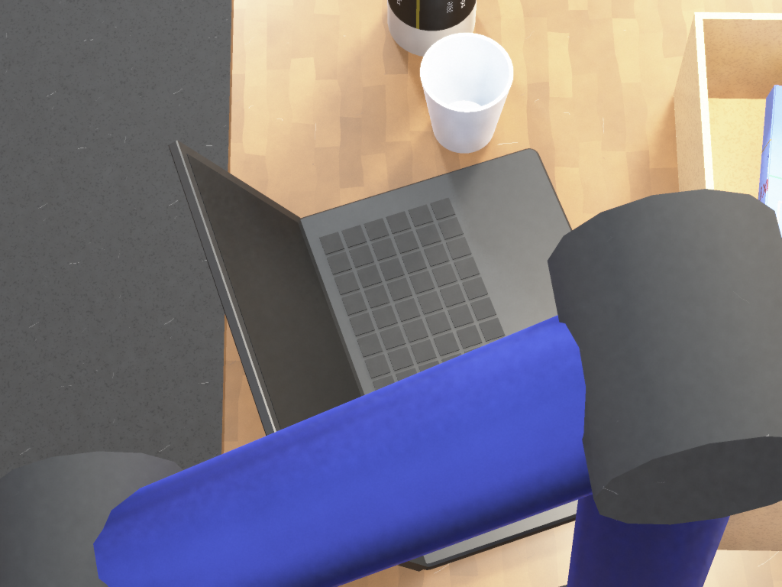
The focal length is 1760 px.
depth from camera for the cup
around 147 cm
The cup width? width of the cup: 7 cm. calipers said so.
7 cm
